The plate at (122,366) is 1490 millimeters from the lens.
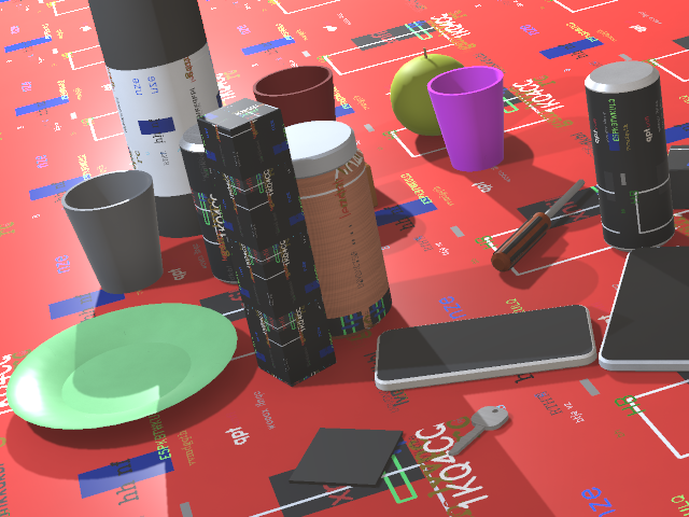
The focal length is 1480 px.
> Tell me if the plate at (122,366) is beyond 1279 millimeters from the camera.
Yes.
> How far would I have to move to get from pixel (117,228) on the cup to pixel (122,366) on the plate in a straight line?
Approximately 184 millimeters.
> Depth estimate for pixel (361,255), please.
Approximately 1432 millimeters.
